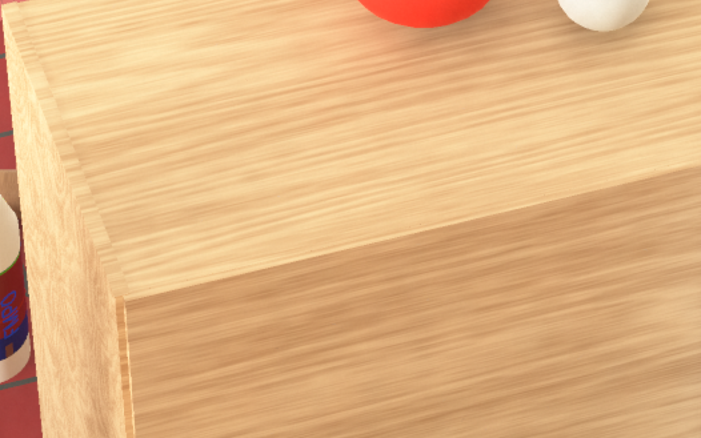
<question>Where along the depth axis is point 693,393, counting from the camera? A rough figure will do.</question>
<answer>Roughly 2.3 m.</answer>
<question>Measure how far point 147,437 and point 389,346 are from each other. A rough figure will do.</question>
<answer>Roughly 0.1 m.</answer>
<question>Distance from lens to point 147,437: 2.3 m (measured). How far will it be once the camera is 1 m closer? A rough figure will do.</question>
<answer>1.3 m.</answer>
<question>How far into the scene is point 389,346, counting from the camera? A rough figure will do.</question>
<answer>Roughly 2.3 m.</answer>
